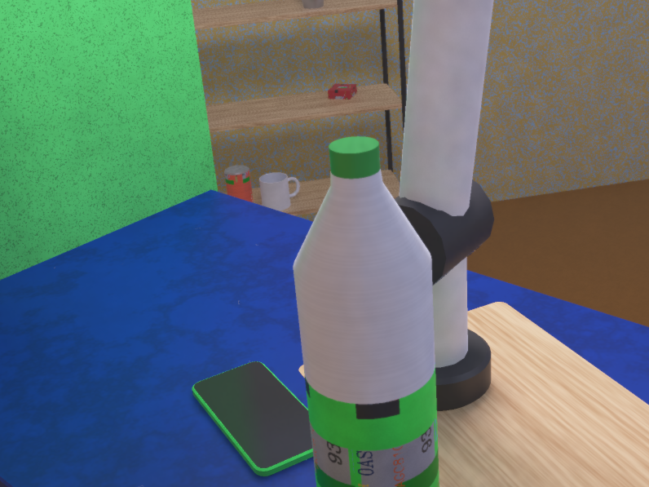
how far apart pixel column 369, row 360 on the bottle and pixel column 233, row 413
299 mm

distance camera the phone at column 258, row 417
800 mm

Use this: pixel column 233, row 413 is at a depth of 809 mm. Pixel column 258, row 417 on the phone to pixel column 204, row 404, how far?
59 mm

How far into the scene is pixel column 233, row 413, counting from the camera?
809 mm

